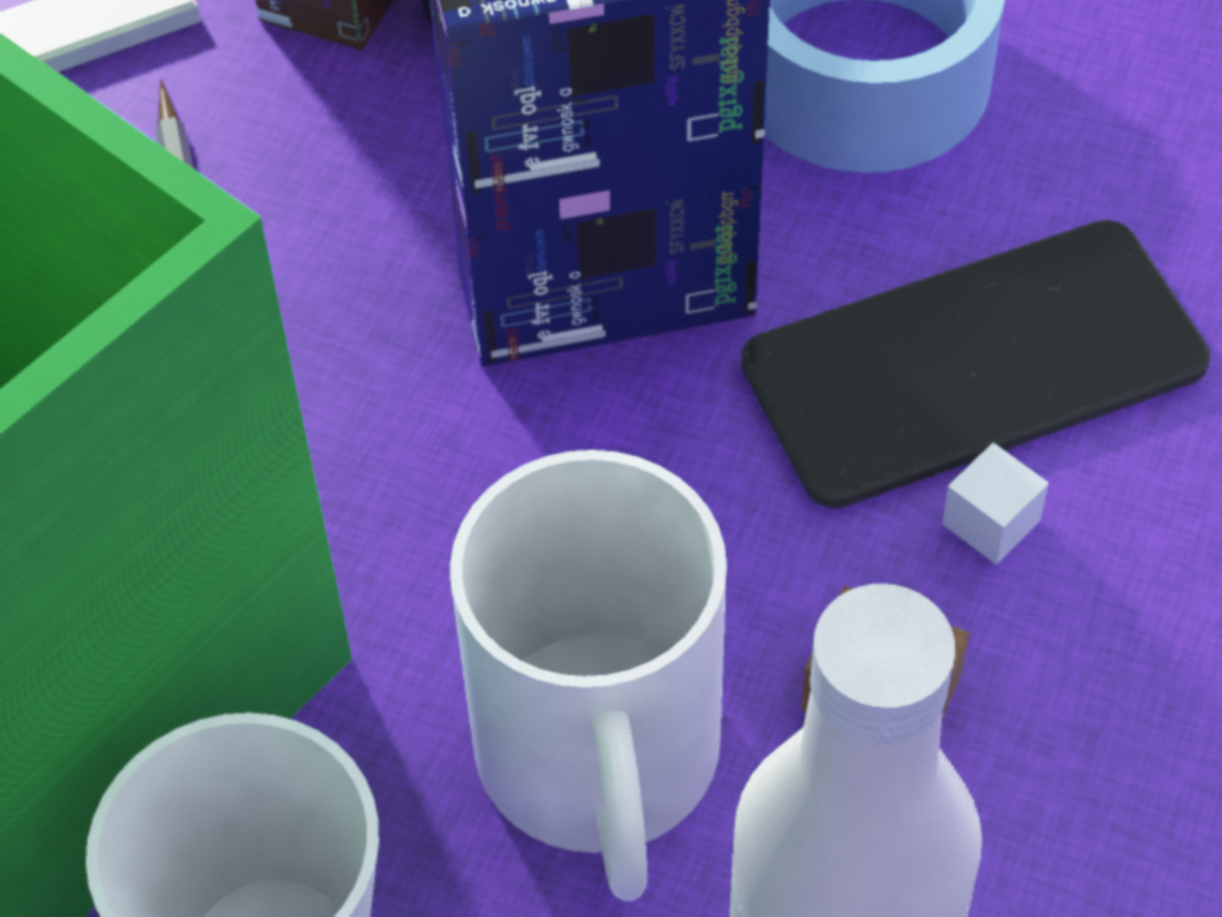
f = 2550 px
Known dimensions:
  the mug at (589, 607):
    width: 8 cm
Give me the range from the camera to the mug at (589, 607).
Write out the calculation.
True span ≈ 8.0 cm (as stated)
Edge pixels: (464, 670), (721, 679)
Apparent span = √((721 - 464)² + (679 - 670)²) = 257 px
Distance = focal length · true span / apparent span = 2550 · 8.0 / 257 = 79.4 cm
